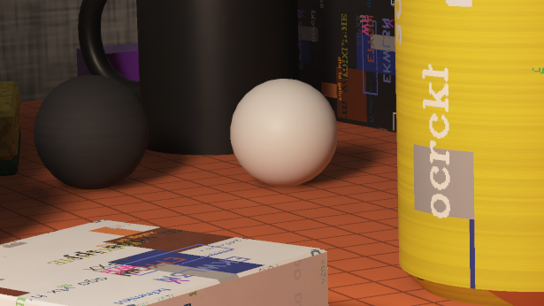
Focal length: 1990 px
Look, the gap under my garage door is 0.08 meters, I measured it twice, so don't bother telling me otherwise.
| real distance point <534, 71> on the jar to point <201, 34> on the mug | 0.3 meters |
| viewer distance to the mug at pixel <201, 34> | 0.81 meters |
